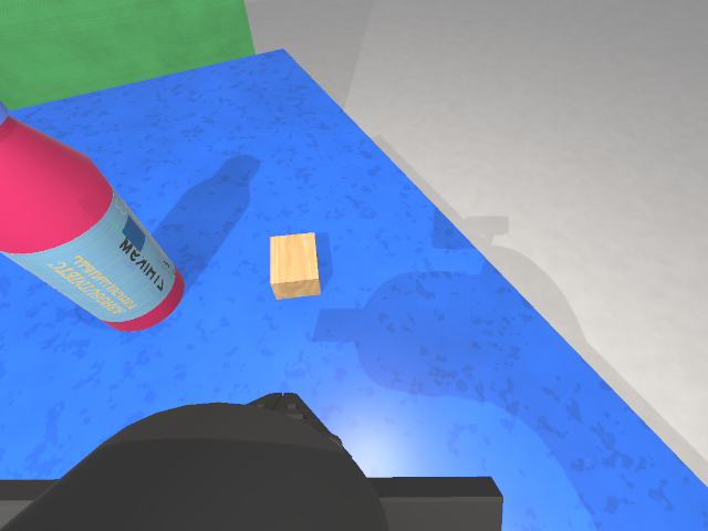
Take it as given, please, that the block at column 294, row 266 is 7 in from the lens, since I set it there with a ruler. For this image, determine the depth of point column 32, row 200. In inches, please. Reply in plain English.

Point column 32, row 200 has a depth from the camera of 4.2 in.

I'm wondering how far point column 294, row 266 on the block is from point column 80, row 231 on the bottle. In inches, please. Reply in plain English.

Point column 80, row 231 on the bottle and point column 294, row 266 on the block are 3.6 in apart.

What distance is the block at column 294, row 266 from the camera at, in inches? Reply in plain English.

The distance from the camera to the block at column 294, row 266 is 7 in.

